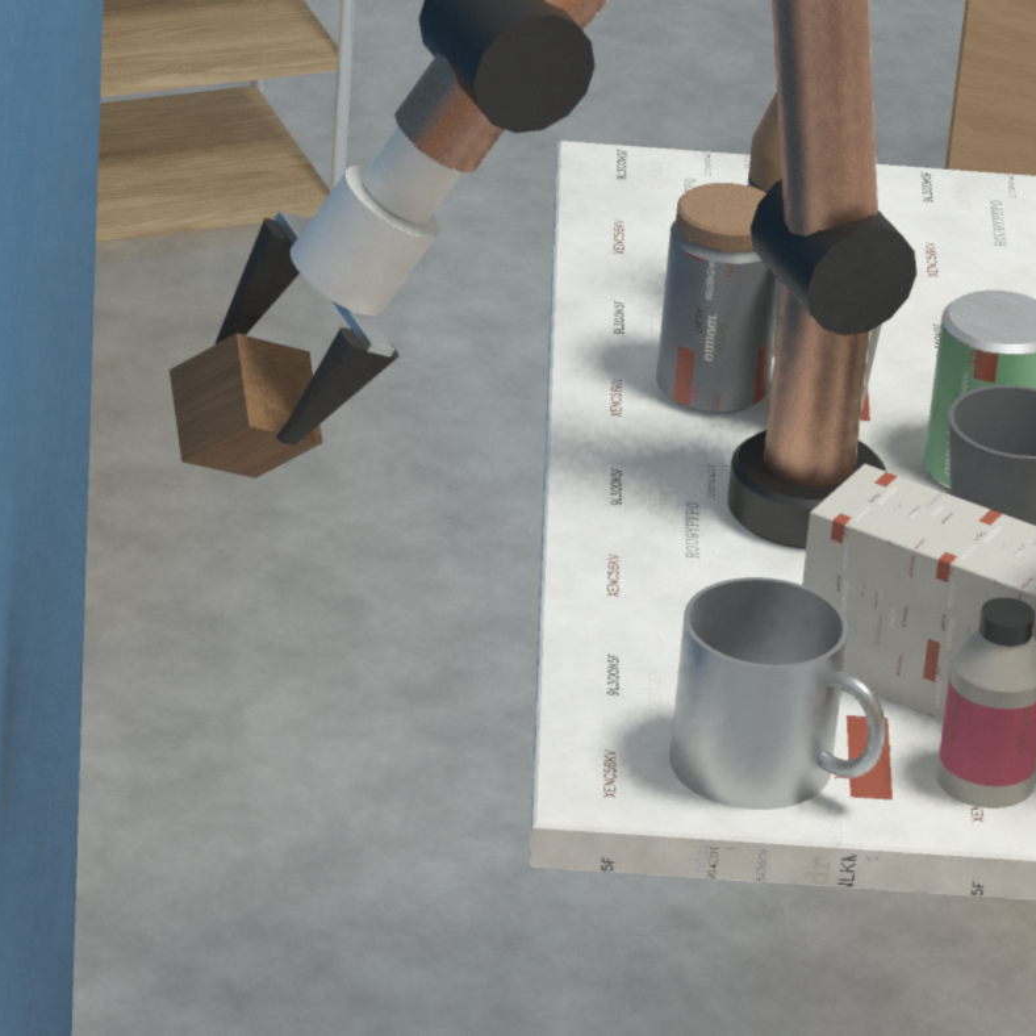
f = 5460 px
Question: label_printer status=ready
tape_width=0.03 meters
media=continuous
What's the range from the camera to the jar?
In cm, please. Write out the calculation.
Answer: Physical size ~ 6.9 cm
Edge pixels: (664, 293), (775, 303)
Size in the image = sqrt((775 - 664)**2 + (303 - 293)**2) = 111 px
Depth = focal length * physical size / size in the image = 5460 * 6.9 / 111 = 339.4 cm
